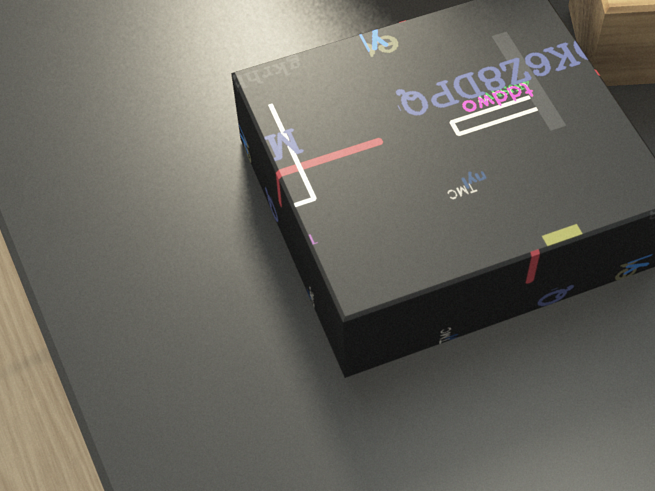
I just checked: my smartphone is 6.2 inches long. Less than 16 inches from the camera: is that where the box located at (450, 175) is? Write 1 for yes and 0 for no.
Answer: 1
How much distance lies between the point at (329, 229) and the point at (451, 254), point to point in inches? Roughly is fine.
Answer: about 1 inch
